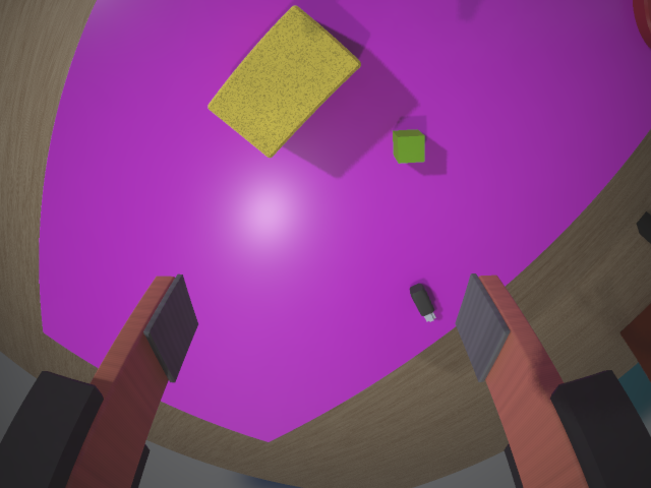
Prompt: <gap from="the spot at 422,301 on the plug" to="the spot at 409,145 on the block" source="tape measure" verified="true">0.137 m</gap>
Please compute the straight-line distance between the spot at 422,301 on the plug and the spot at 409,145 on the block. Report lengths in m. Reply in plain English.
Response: You said it's 0.137 m.

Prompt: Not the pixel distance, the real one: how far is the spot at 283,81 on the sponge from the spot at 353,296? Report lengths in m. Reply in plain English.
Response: It comes to 0.183 m.

